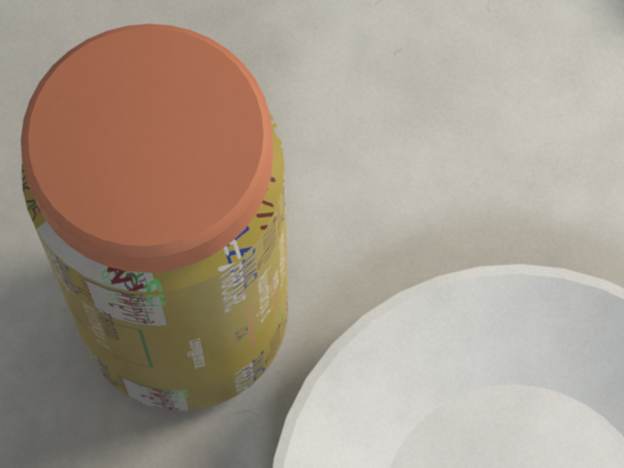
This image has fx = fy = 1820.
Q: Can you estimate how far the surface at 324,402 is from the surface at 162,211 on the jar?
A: 131 mm
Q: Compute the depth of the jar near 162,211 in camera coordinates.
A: 405 mm
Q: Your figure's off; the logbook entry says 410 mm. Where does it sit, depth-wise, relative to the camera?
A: 410 mm
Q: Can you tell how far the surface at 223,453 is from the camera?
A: 539 mm
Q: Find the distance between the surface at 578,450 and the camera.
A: 536 mm
